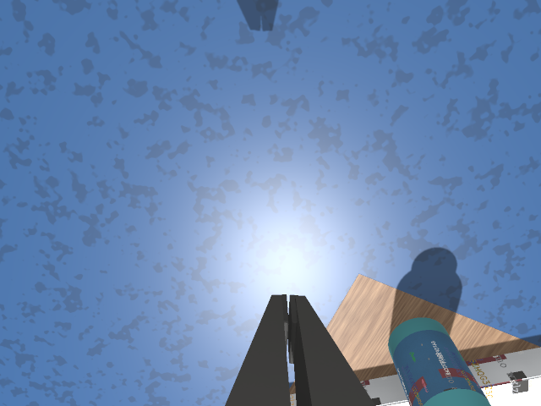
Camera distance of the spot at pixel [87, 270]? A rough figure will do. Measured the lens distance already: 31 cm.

31 cm

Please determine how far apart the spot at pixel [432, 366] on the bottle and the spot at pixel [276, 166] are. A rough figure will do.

roughly 16 cm

